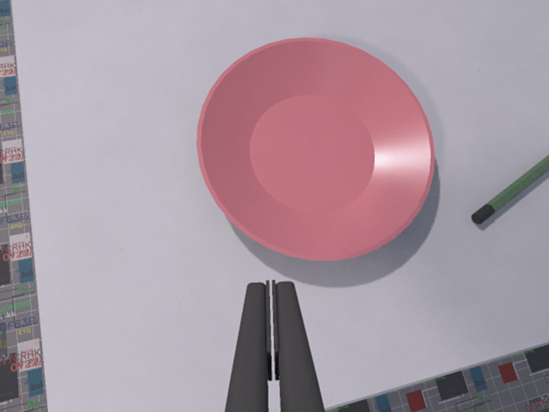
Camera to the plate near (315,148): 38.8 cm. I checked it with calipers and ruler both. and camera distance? That's given as 38.8 cm.
